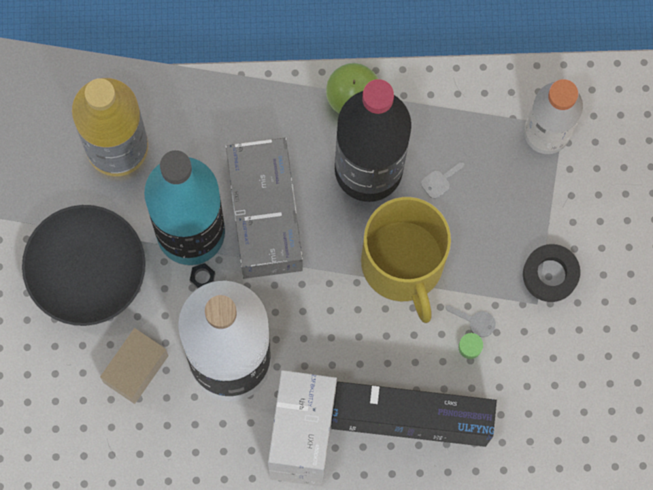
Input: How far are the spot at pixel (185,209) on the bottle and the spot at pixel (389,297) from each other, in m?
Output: approx. 0.3 metres
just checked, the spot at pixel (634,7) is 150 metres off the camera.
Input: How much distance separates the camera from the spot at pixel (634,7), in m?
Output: I think there's been a mix-up: it looks like 3.3 metres, not 150 metres.
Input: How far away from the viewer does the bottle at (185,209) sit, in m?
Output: approx. 2.18 metres
